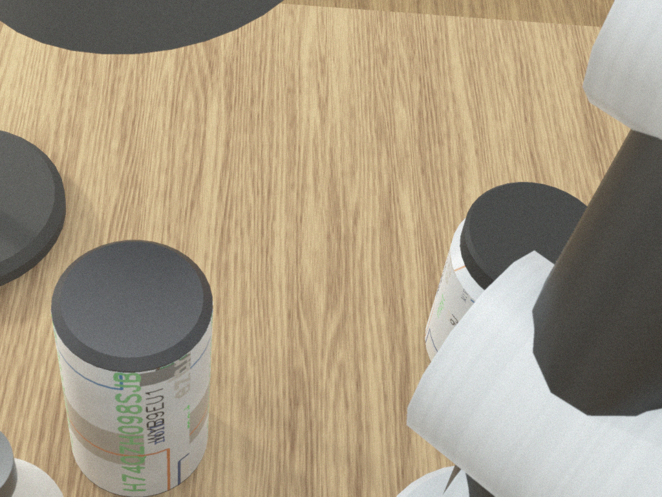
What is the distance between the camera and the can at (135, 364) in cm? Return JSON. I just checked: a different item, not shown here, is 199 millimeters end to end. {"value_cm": 46}
